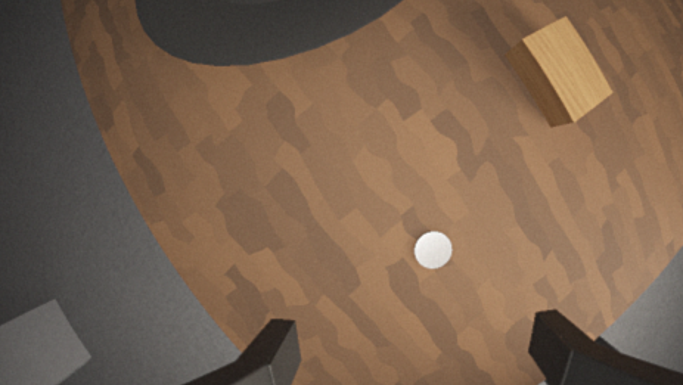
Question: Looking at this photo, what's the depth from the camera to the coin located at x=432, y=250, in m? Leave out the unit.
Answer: 0.201

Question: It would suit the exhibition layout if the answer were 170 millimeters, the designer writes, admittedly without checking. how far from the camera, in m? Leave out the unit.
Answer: 0.201

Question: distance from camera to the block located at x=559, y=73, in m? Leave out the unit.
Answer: 0.157

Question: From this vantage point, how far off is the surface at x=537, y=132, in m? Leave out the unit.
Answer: 0.19

